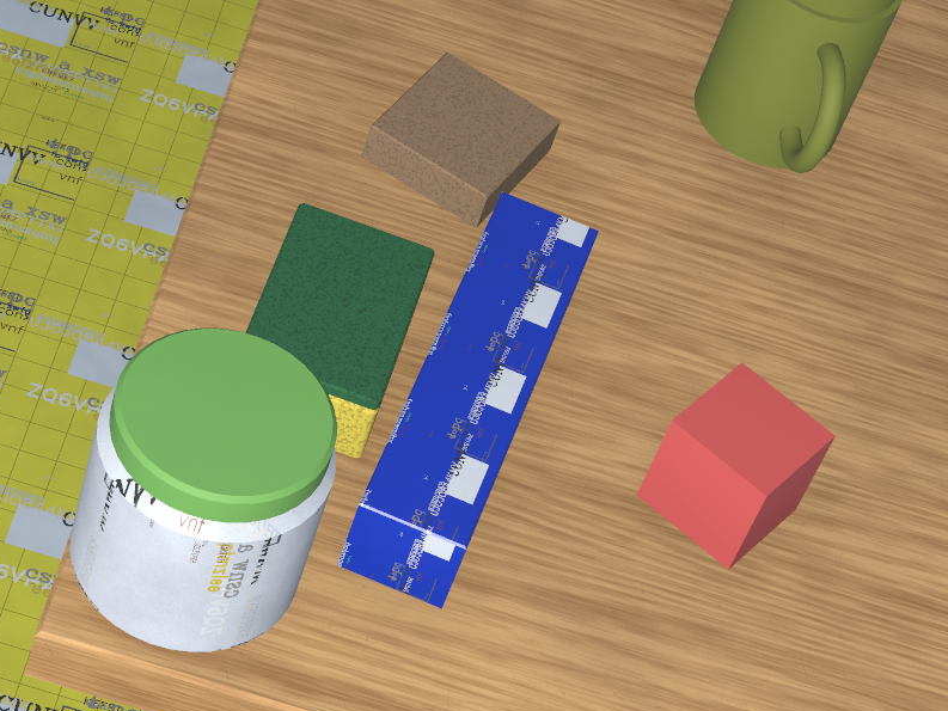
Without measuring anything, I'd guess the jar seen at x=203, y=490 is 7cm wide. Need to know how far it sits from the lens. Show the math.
Real size ≈ 8.6 cm
Edge pixels: (88, 461), (319, 518)
Size in pixels = sqrt((319 - 88)^2 + (518 - 461)^2) = 238 px
Focal length ≈ 2950 px
Depth = focal length * real size / size in pixels = 2950 * 8.6 / 238 = 106.6 cm
